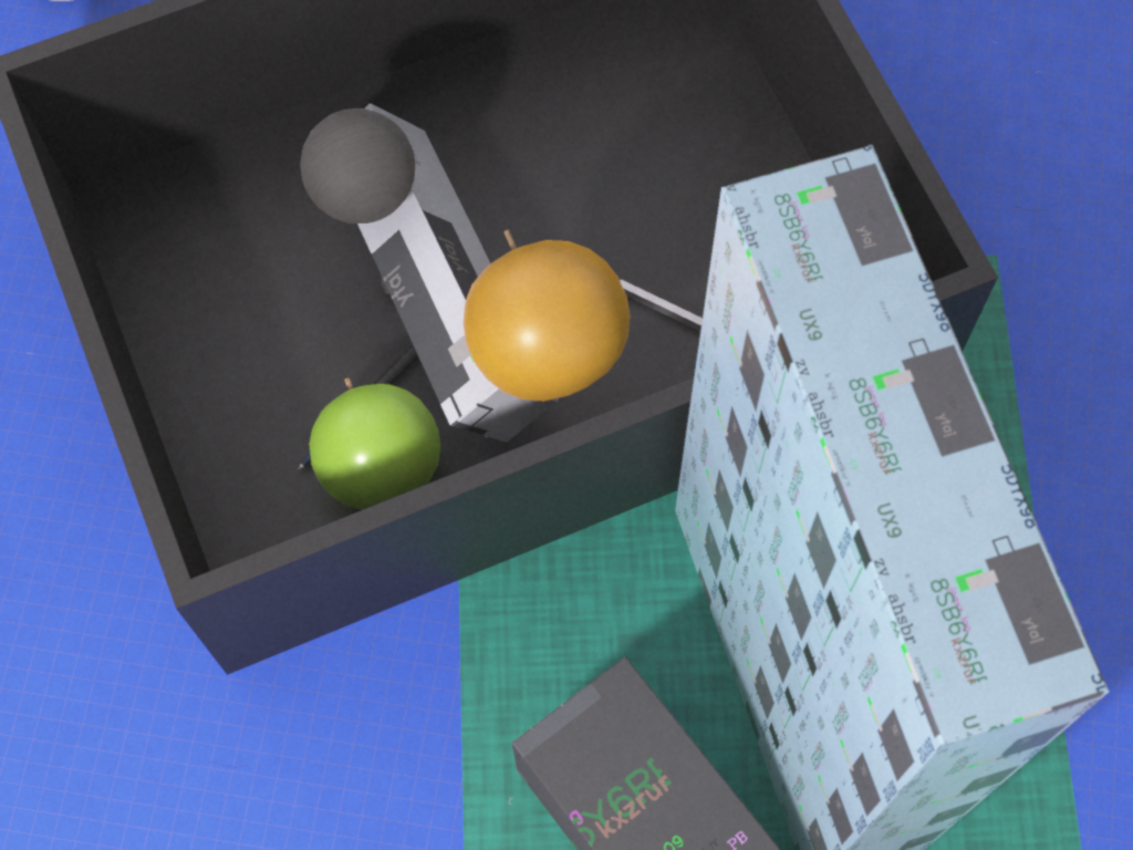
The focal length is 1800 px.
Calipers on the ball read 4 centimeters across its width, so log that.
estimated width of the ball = 4 centimeters
